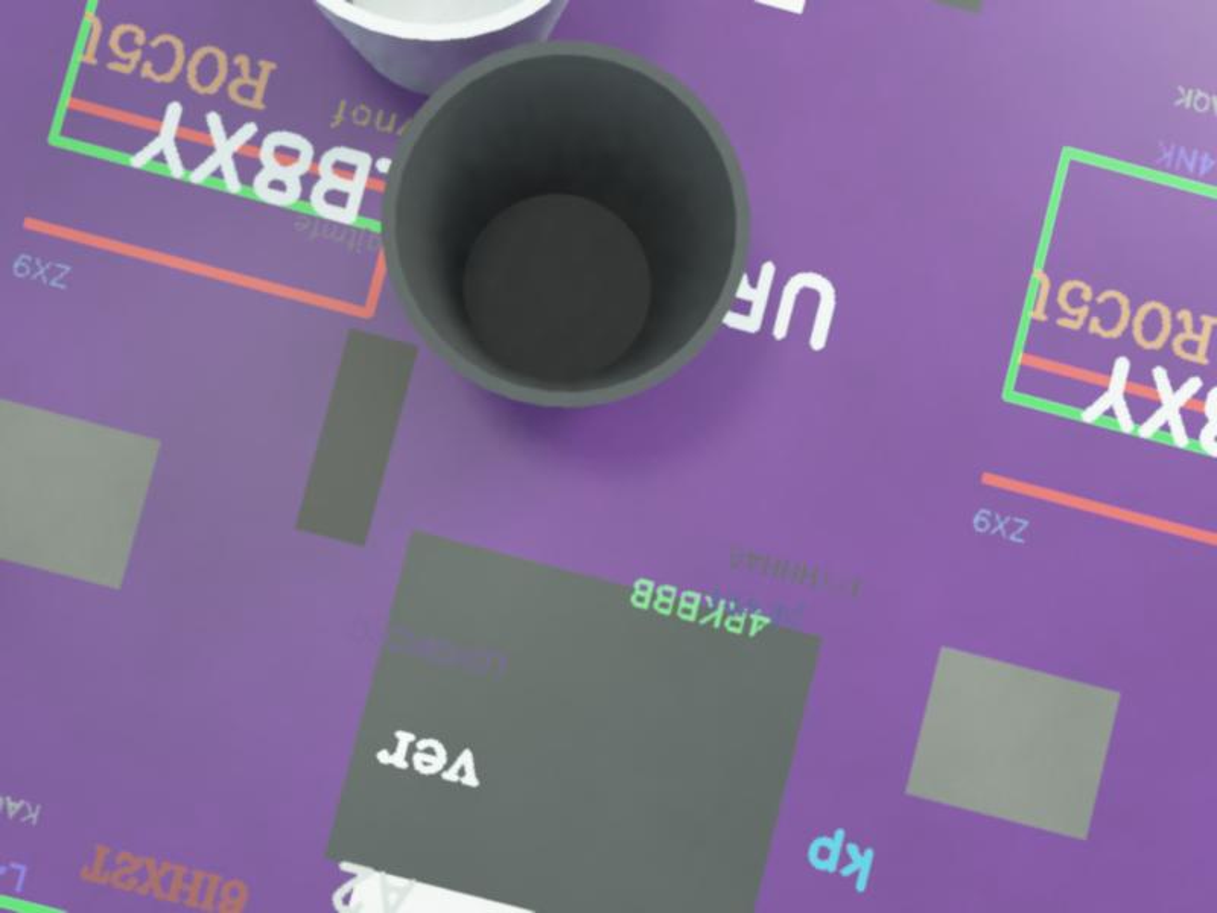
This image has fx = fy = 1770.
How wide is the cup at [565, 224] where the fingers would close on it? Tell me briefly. Close to 0.076 m.
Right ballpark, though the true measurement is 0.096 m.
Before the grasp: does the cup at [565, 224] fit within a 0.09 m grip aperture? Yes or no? No
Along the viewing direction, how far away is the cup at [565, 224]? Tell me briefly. 0.567 m.
